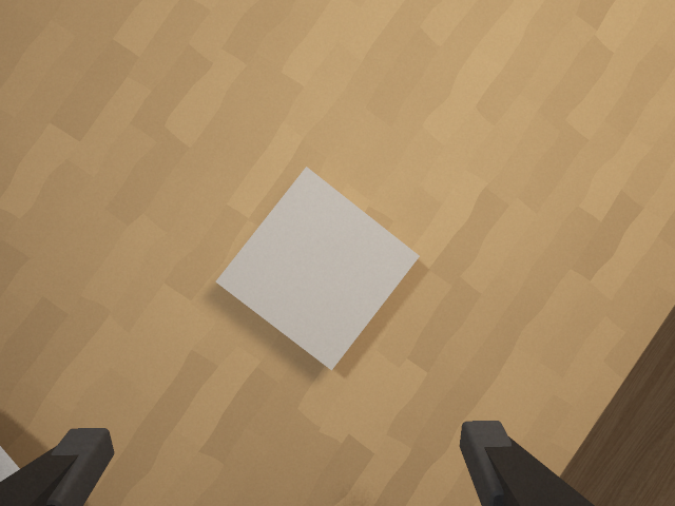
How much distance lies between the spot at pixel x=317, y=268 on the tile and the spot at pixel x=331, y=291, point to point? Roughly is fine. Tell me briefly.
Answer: I'd say 1 centimeter.
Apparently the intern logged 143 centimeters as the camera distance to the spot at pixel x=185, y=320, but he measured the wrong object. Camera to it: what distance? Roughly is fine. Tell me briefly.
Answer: The depth is 19 centimeters.
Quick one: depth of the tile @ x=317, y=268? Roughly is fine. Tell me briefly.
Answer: About 18 centimeters.
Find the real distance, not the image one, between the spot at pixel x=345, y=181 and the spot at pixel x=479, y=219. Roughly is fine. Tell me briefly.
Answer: Around 6 centimeters, point to point.
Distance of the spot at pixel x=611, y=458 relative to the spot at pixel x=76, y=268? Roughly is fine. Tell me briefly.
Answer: 103 centimeters or so.
